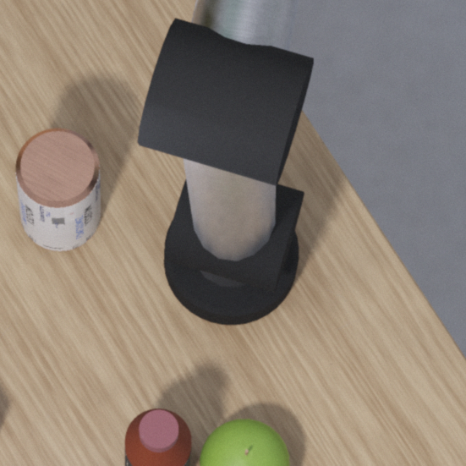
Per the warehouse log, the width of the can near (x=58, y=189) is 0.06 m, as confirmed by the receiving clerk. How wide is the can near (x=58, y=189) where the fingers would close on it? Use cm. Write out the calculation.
Physical size = 6.0 cm (from the question)
There's nothing to calculate: the width is 6.0 cm.
